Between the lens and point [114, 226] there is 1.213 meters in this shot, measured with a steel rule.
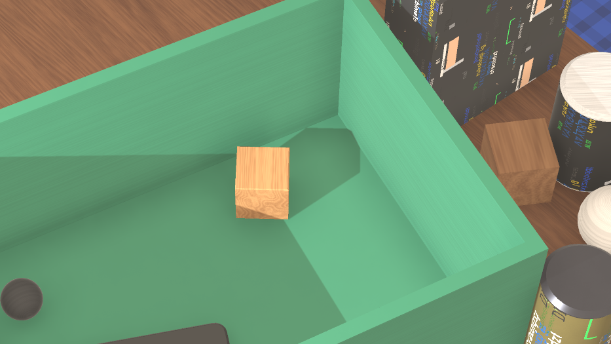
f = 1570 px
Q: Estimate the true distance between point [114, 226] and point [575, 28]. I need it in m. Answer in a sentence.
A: I get 1.277 meters.
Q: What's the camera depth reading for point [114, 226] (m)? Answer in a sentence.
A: It's 1.213 meters away.
